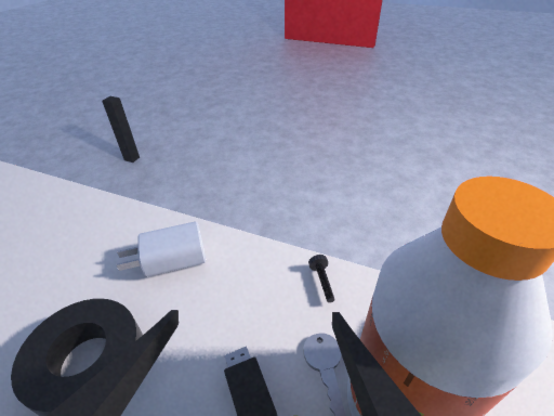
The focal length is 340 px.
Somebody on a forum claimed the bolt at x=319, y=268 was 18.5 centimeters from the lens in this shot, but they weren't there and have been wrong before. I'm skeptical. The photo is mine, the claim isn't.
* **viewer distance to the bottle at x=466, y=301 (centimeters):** 10.2
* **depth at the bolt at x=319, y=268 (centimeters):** 25
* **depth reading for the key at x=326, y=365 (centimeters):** 20.4
